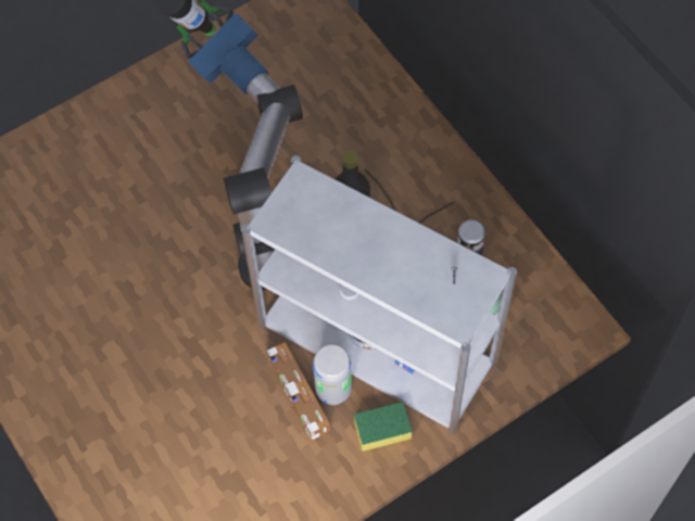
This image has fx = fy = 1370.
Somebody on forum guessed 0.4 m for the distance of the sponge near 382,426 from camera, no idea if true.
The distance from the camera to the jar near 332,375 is 2.6 m.
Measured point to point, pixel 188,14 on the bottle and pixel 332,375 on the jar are 0.8 m apart.
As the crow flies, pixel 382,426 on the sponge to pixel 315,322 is 0.3 m.
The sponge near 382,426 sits 2.6 m from the camera.
